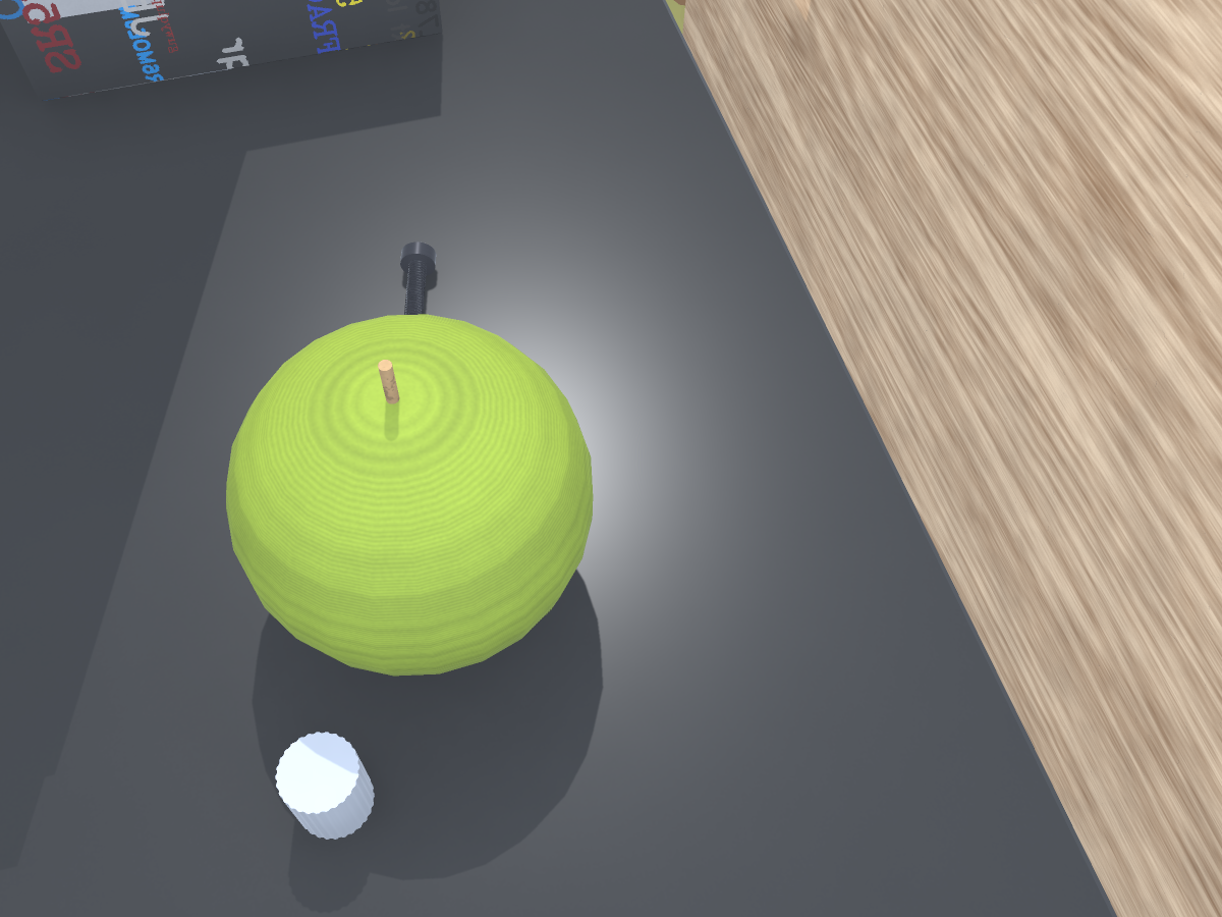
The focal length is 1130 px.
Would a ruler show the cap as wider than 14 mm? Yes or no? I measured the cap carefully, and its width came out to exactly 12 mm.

no

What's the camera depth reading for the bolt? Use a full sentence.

The distance from the camera to the bolt is 235 mm.

